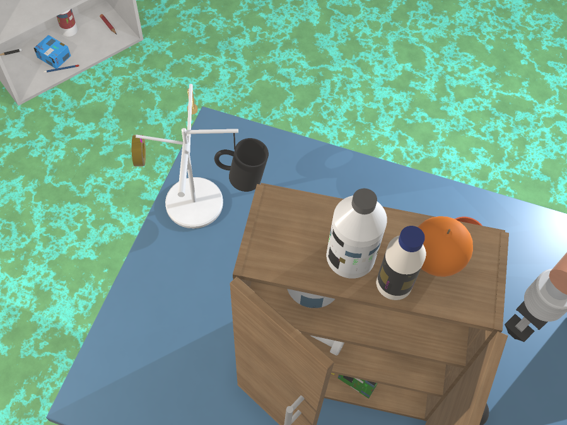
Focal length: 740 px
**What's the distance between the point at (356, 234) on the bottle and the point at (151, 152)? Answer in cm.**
168.5 cm

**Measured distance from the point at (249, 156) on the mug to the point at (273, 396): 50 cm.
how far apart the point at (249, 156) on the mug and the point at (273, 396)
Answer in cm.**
50 cm

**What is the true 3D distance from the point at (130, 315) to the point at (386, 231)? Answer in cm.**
65.9 cm

